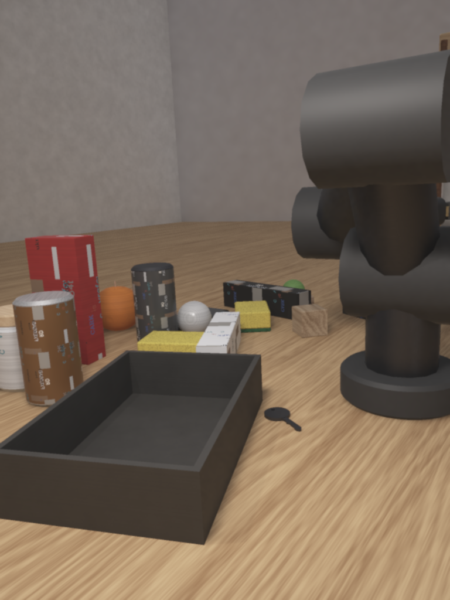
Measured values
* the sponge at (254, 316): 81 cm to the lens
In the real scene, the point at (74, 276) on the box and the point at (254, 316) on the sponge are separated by 29 cm, point to point.
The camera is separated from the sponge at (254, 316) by 81 cm.
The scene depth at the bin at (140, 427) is 49 cm.
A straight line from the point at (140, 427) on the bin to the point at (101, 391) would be 6 cm long.
